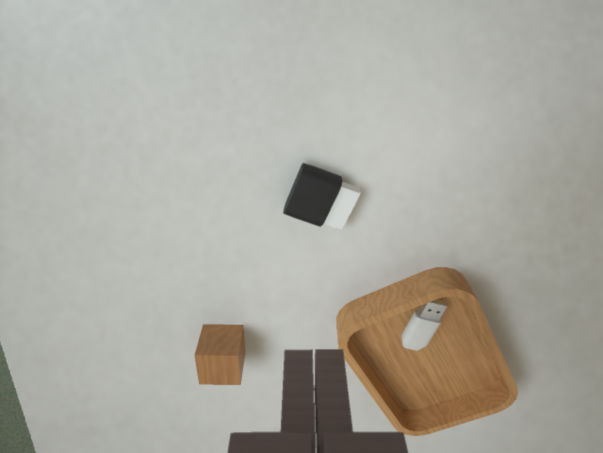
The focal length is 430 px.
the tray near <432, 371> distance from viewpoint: 11.2 in
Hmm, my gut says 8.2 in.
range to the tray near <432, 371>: 11.2 in
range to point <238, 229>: 9.1 in
